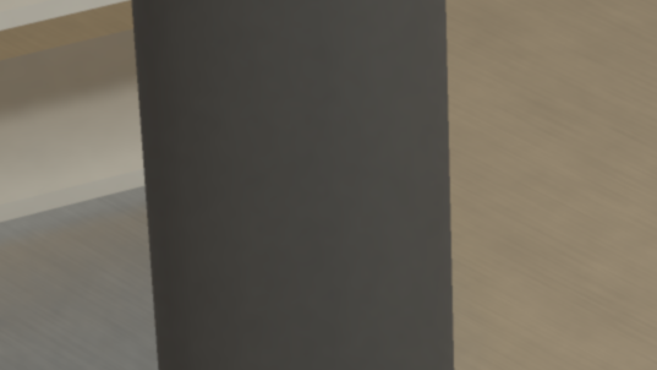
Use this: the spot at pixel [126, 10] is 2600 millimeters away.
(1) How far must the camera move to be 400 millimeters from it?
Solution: 2200 millimeters
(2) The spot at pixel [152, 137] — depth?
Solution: roughly 729 millimeters
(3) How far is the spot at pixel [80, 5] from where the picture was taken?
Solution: roughly 2336 millimeters
